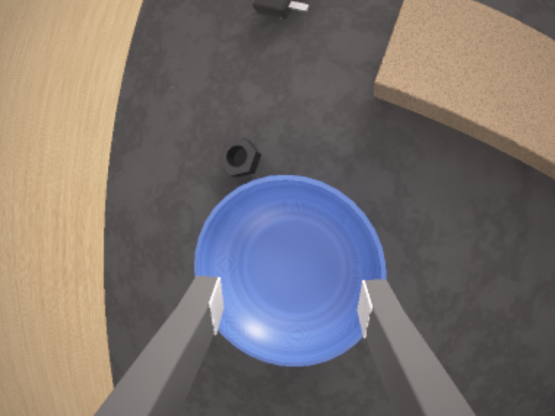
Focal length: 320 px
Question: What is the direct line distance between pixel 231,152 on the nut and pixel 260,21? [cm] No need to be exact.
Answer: approximately 12 centimetres

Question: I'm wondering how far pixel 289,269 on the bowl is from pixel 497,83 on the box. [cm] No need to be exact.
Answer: approximately 19 centimetres

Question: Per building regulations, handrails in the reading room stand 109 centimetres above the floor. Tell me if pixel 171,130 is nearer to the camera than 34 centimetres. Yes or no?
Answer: yes

